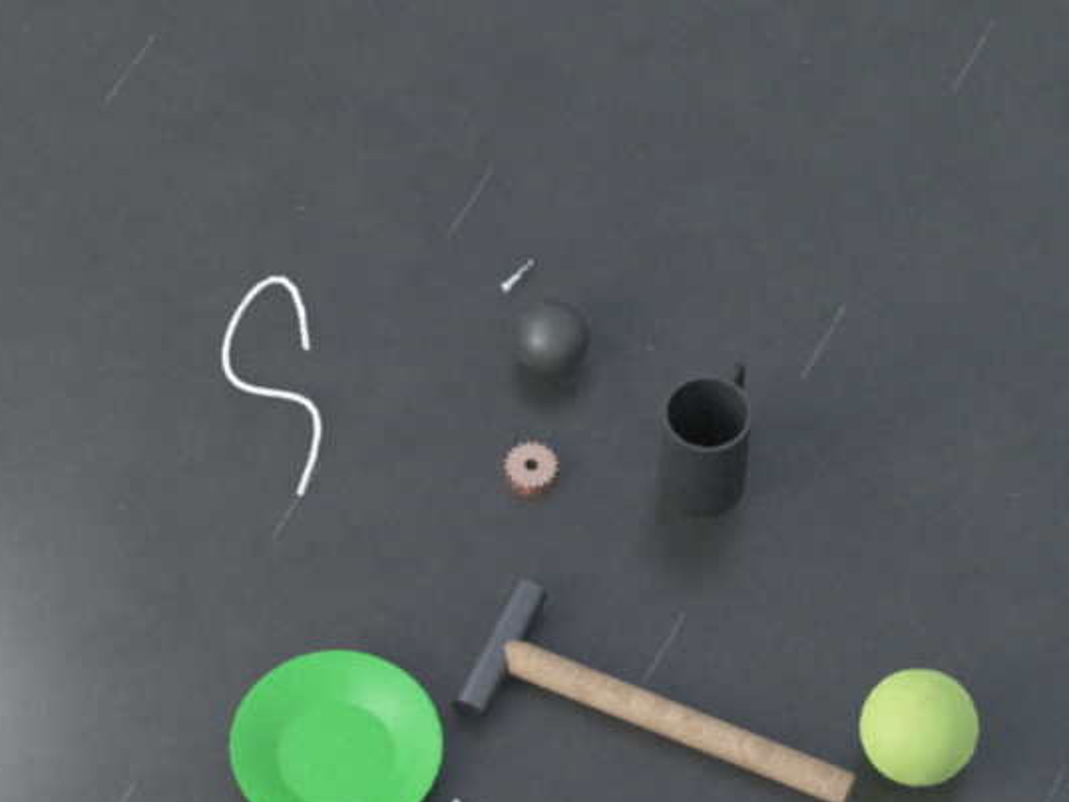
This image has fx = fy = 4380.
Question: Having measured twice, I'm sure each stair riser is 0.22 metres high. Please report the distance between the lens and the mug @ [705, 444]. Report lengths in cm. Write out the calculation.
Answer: Actual size ≈ 10.9 cm
Endpoints: (699, 518), (709, 377)
Size in pixels = √((709 − 699)² + (518 − 377)²) = 141 px
Depth = focal length × actual size ÷ size in pixels = 4380 × 10.9 ÷ 141 = 338.6 cm
